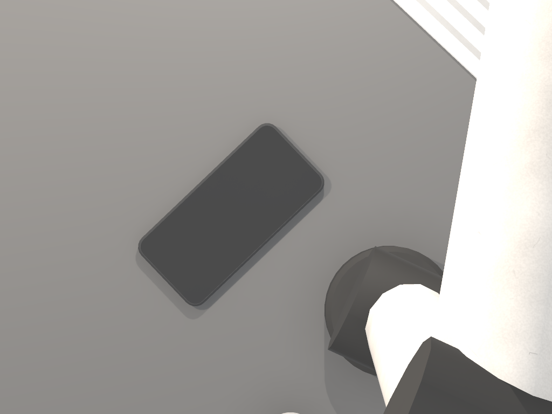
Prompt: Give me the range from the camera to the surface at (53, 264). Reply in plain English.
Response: Maybe 1308 mm.

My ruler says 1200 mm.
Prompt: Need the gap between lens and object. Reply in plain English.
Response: Based on your figure, 1200 mm.

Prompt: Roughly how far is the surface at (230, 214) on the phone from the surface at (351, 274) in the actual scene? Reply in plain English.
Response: It comes to 96 mm.

